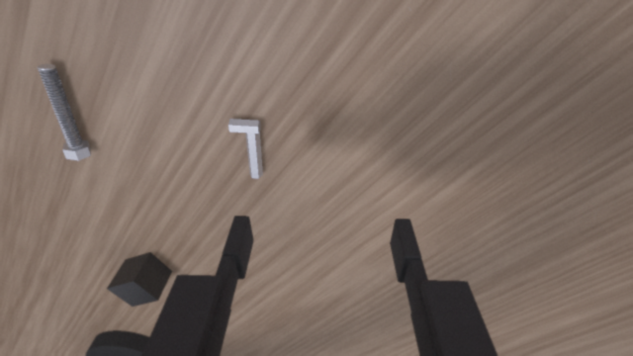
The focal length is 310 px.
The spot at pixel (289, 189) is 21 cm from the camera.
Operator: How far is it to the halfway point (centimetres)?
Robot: 10.5 cm.
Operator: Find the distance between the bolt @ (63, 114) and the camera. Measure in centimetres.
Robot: 17.2 cm.
